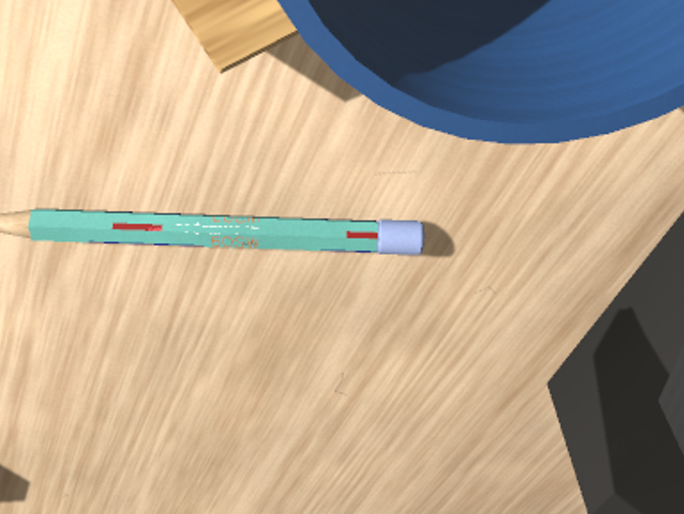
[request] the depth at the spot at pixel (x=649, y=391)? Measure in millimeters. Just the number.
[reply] 211
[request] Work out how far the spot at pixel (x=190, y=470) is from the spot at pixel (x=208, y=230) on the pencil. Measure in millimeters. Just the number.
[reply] 133
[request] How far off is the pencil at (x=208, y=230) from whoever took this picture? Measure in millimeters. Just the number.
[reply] 206
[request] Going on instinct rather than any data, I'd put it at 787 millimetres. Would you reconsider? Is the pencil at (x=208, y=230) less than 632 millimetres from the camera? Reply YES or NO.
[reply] YES.
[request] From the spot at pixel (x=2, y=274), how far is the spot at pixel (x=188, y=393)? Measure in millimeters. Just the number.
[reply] 79
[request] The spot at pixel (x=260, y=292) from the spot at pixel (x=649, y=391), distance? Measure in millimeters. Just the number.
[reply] 121
